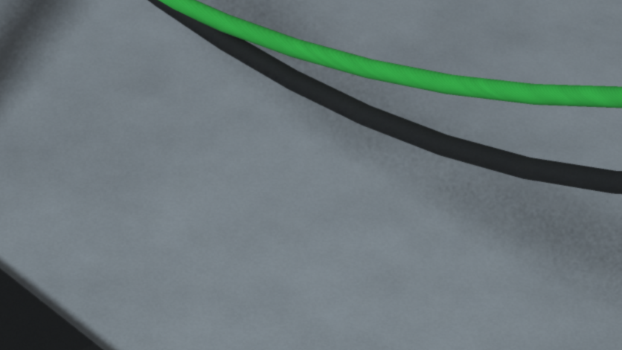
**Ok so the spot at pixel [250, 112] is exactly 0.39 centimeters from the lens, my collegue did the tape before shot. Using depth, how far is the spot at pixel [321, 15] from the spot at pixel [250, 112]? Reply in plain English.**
Around 6.1 centimeters.

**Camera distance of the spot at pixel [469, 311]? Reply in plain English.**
75.4 centimeters from the camera.

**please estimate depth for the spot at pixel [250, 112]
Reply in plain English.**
0.39 centimeters can't be right. It looks like about 82.9 centimeters.

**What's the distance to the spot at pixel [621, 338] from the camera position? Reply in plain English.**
I'd say 74.8 centimeters.

